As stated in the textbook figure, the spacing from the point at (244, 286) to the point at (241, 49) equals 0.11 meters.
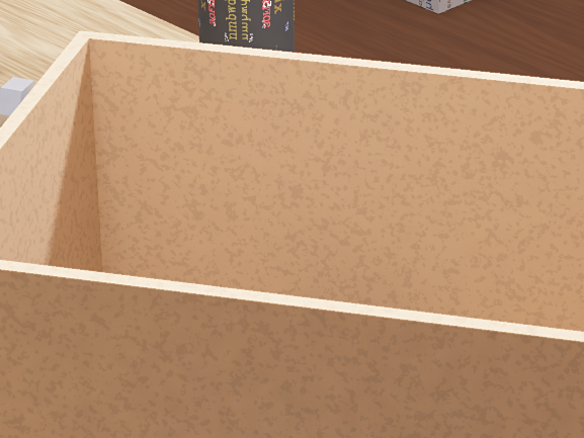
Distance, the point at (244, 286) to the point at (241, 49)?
0.11 meters
